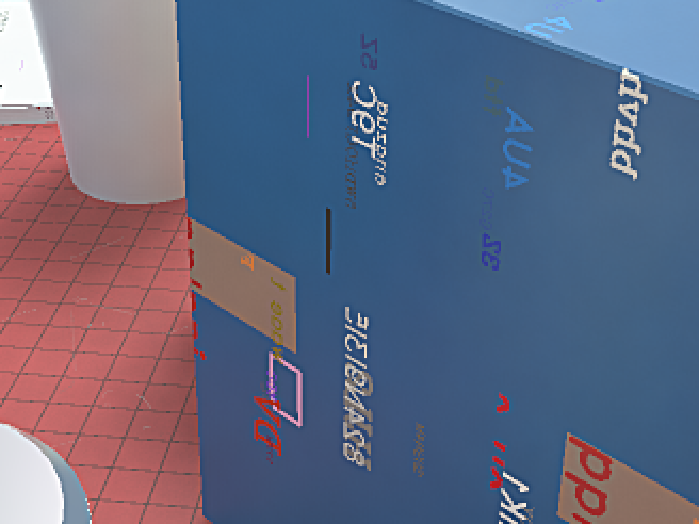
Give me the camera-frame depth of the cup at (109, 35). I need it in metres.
0.495 metres

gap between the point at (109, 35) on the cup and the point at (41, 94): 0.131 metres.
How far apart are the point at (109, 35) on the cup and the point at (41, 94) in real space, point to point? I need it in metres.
0.131 metres

